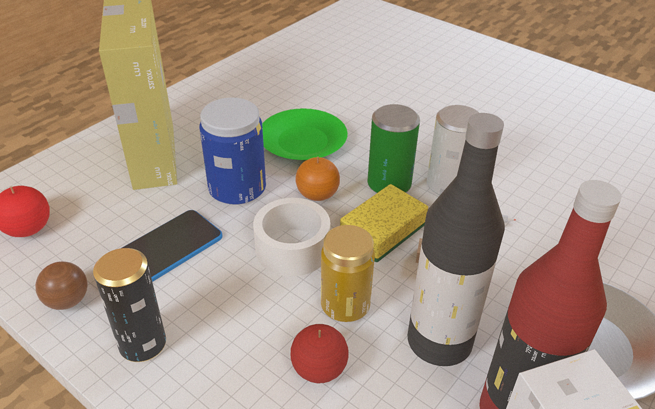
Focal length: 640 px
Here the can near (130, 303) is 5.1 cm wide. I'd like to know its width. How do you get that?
Actual size = 5.1 cm (from the question)
Answer: 5.1 cm
